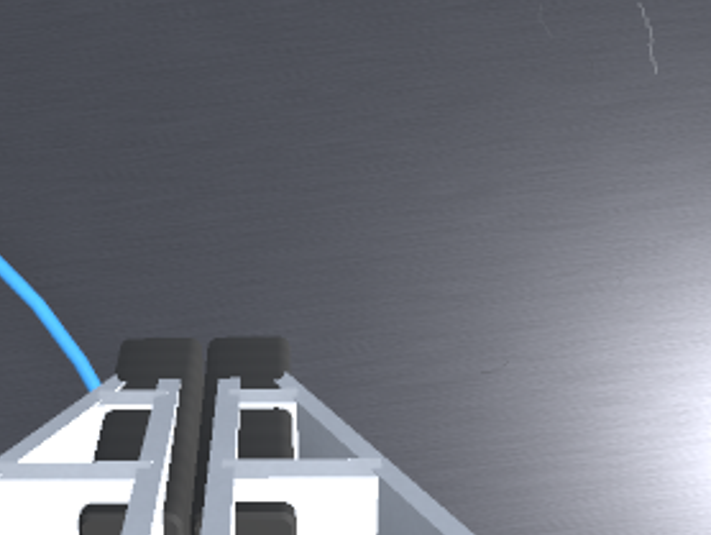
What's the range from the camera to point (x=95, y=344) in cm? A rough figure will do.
Approximately 21 cm
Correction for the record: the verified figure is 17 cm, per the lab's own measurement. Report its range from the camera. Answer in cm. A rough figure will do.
17 cm
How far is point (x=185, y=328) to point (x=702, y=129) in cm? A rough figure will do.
Approximately 10 cm
